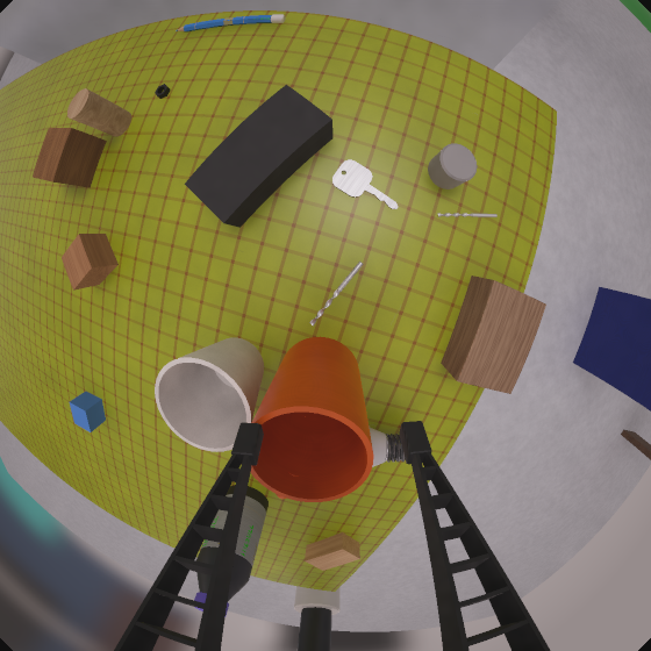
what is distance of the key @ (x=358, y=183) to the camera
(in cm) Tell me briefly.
Roughly 18.9 cm from the viewpoint.
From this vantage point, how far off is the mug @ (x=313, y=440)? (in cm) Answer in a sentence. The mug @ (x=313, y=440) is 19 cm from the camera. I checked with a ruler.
It's 19 cm away.
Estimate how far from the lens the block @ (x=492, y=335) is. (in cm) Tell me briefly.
17.8 cm from the camera.
